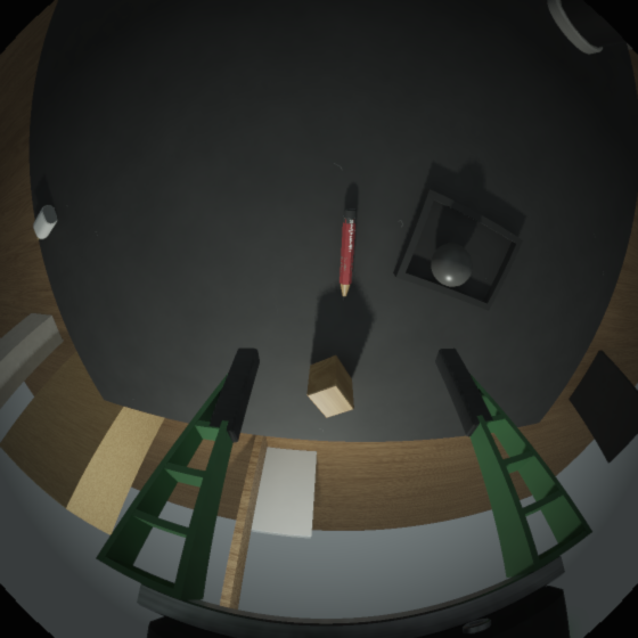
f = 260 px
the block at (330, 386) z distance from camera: 245 mm
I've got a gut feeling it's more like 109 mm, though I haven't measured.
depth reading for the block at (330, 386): 245 mm
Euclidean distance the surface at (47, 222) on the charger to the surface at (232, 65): 296 mm
